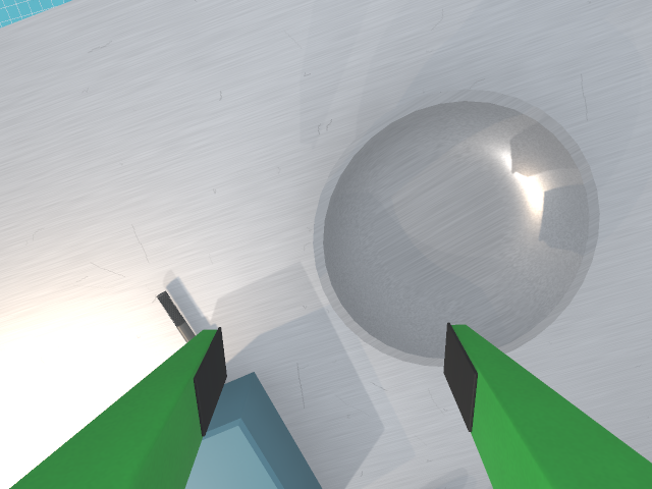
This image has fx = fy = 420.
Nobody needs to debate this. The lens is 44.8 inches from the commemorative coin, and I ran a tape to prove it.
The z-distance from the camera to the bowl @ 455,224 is 5.5 inches.
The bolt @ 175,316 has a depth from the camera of 5.9 inches.
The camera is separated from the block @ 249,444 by 5.3 inches.
